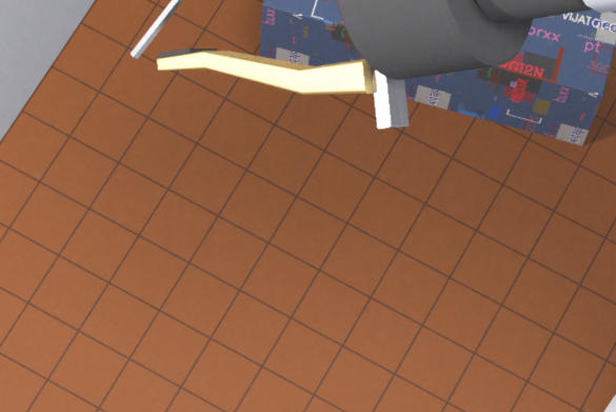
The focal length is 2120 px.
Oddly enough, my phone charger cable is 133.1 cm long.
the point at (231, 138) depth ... 119.7 cm
